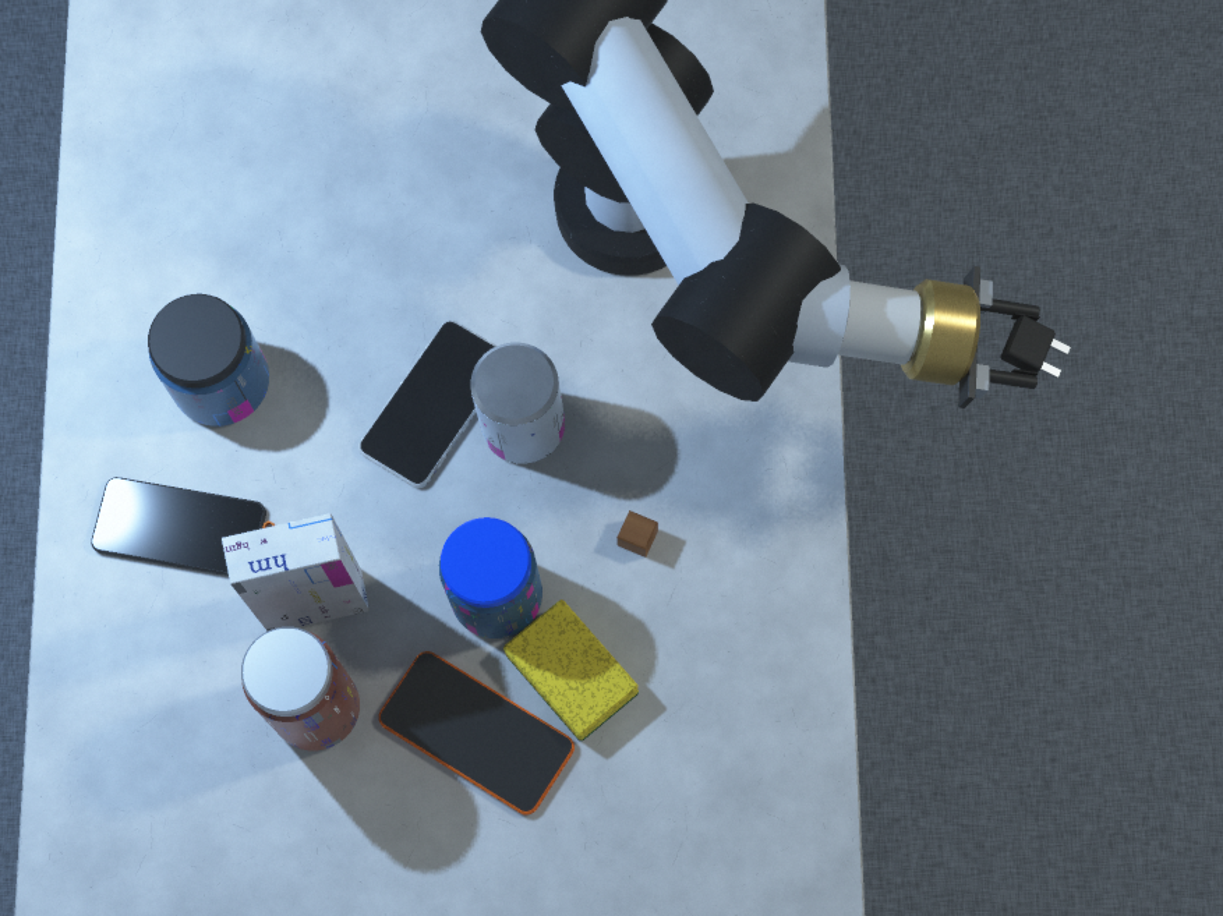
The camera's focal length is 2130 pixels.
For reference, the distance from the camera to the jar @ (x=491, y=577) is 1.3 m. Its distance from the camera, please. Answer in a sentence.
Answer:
It's 1.3 m, as stated.
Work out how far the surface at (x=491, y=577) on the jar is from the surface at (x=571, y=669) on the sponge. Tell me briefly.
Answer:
0.09 m
